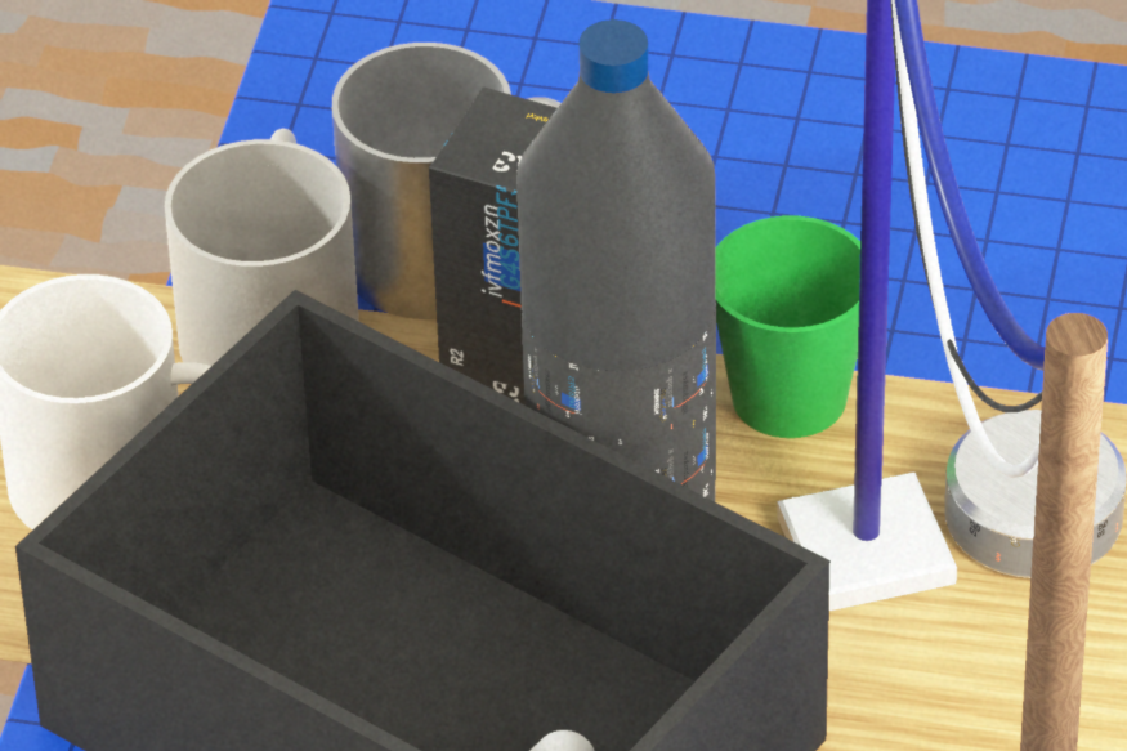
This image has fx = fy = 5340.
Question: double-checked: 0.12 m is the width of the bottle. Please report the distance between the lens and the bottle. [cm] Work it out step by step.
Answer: True size = 12.0 cm (from the question)
Edges: (519, 260), (715, 260)
Size in the image = 715 − 519 = 196 px
Depth = focal length × true size ÷ size in the image = 5340 × 12.0 ÷ 196 = 326.9 cm
